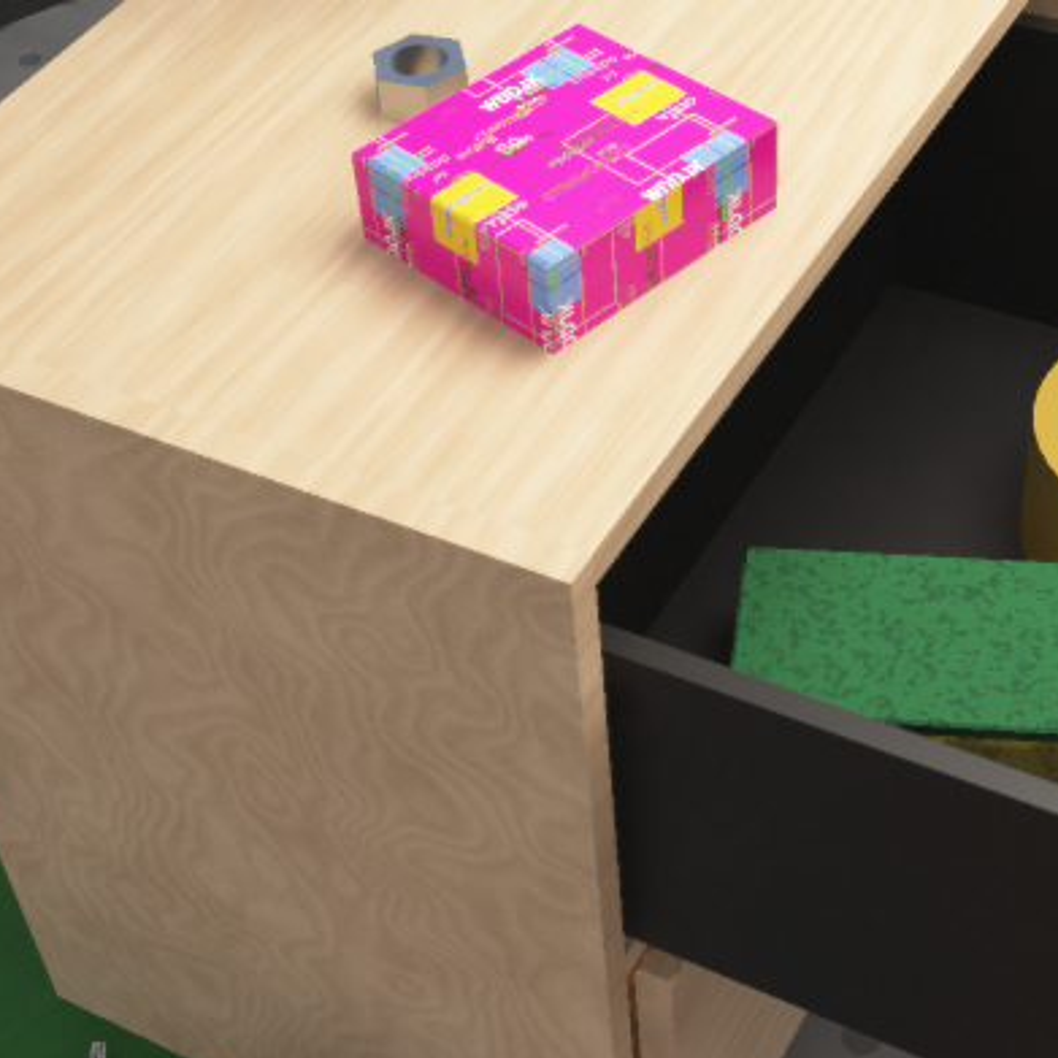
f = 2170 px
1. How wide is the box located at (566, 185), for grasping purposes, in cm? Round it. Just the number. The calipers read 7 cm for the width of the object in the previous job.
9
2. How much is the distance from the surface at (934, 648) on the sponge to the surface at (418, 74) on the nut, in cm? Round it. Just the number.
23
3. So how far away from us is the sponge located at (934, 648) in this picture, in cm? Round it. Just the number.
64
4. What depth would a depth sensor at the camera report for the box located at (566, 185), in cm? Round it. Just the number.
55
